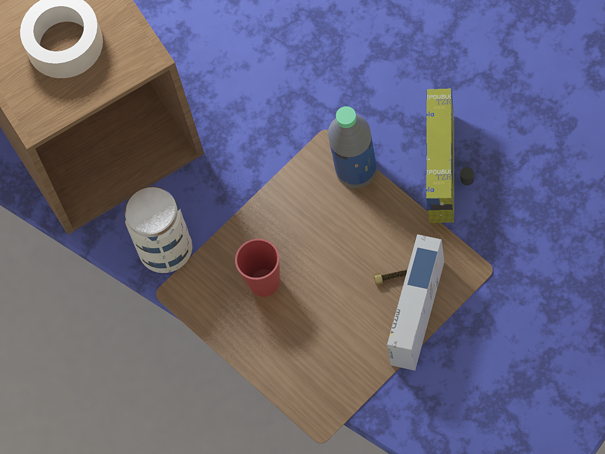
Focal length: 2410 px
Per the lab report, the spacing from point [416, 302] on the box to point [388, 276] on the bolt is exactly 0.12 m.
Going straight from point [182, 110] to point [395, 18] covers 0.44 m.
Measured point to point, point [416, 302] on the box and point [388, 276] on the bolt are 0.12 m apart.
